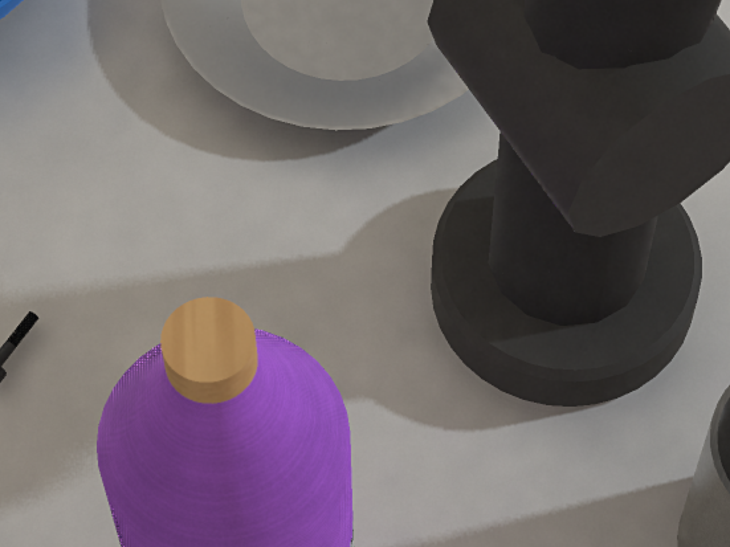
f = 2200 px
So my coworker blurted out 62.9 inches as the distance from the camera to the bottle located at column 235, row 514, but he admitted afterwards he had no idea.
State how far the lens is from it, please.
28.8 inches
